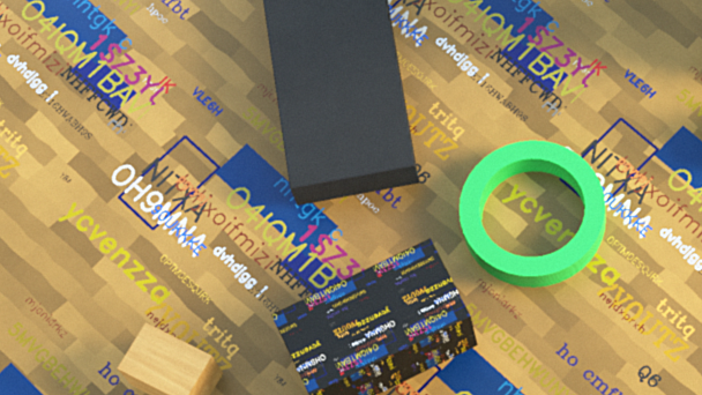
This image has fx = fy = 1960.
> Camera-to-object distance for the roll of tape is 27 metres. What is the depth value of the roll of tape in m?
27 metres can't be right. It looks like about 1.42 metres.
